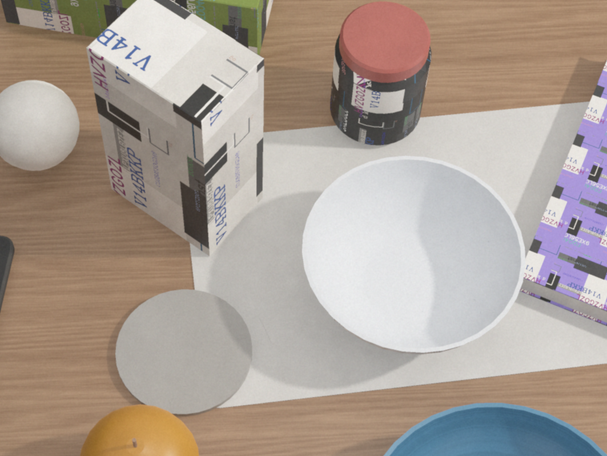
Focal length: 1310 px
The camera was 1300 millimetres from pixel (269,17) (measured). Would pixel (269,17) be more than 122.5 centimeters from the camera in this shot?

Yes

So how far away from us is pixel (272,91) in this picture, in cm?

125.6 centimeters

